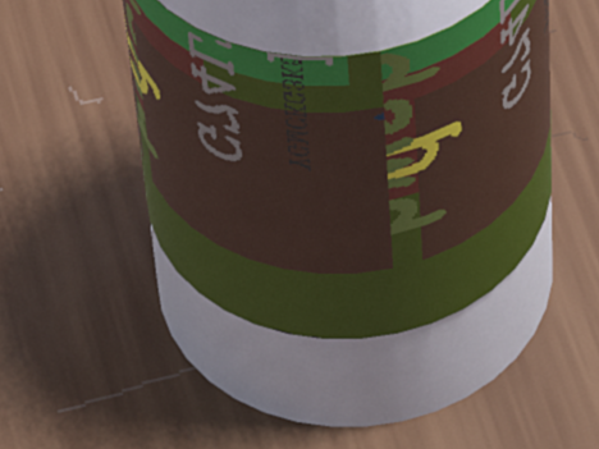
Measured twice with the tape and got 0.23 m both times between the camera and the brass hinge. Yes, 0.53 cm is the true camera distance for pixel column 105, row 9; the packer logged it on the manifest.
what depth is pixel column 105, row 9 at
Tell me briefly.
0.53 cm can't be right. It looks like about 0.525 m.

